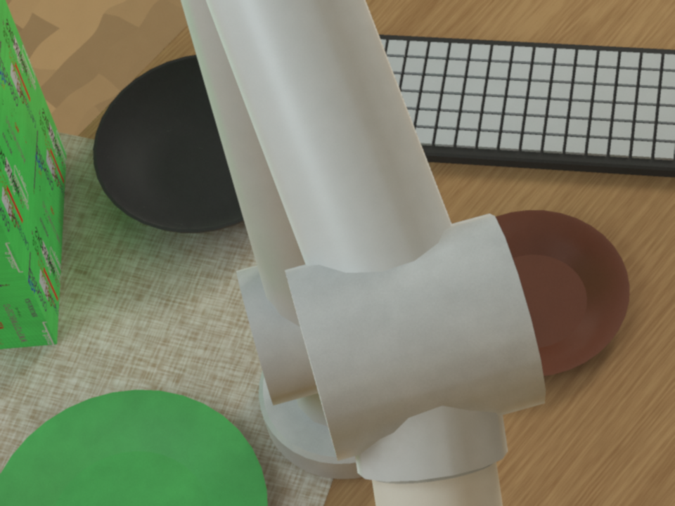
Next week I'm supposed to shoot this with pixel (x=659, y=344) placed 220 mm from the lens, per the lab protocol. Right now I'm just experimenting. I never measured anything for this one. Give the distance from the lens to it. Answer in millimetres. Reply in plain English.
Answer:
I'd say 1739 mm.
